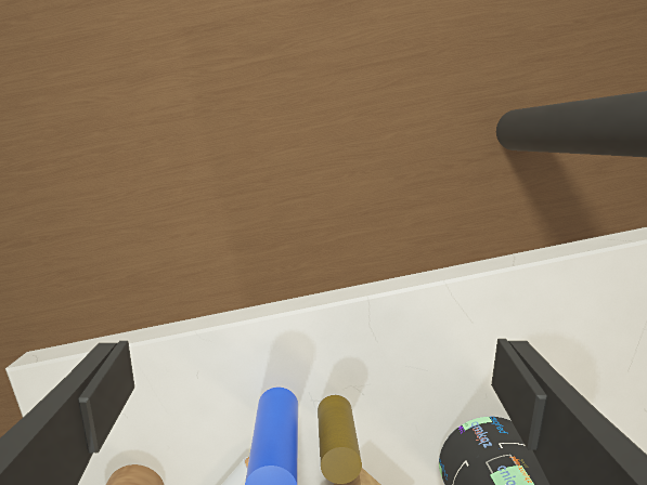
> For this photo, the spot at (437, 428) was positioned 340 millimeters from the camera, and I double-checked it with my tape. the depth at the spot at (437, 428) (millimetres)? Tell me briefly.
340 millimeters, going by the figure you gave.
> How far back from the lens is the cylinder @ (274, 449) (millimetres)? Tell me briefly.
263 millimeters from the camera.
